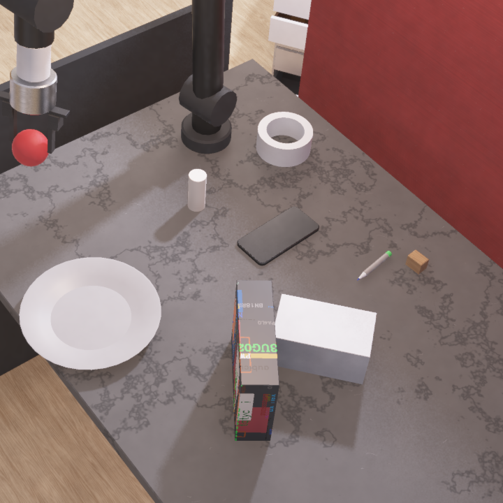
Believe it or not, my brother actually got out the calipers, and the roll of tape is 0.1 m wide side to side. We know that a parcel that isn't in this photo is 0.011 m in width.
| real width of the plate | 0.2 m |
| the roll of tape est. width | 0.1 m |
